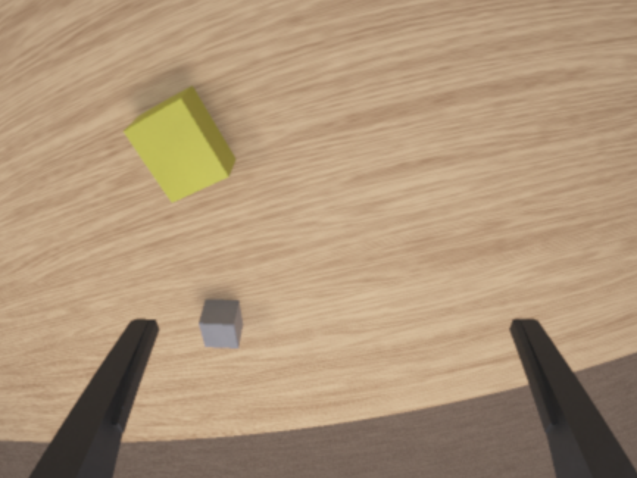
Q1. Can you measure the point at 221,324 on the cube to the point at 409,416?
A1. 205.5 centimetres

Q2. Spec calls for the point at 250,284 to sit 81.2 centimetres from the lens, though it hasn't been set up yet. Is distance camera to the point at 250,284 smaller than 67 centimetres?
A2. Yes

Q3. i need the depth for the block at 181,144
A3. 25.6 centimetres

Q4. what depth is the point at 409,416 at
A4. 214 centimetres

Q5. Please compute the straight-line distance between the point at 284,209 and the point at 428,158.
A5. 10.4 centimetres

